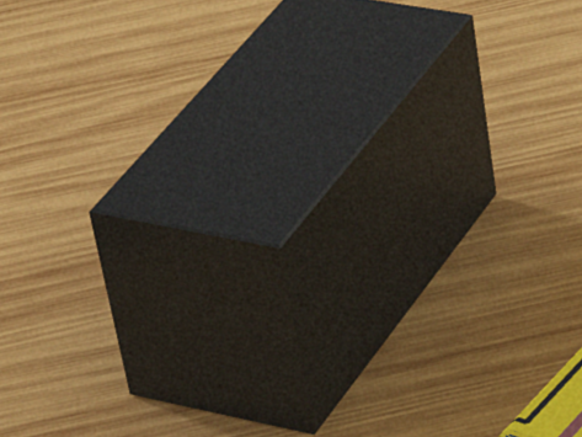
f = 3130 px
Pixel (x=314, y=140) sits 438 millimetres from the camera.
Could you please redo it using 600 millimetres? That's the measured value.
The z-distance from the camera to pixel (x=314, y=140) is 600 millimetres.
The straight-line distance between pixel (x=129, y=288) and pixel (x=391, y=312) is 55 millimetres.
